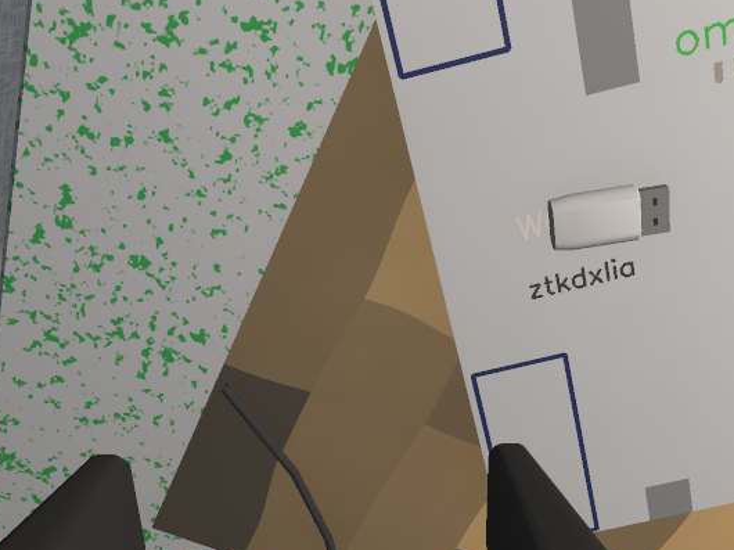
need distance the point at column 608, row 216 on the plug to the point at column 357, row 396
113mm
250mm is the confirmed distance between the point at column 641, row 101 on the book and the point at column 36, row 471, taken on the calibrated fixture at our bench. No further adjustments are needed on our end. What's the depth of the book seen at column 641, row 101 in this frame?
223mm
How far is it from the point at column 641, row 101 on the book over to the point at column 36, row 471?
250mm
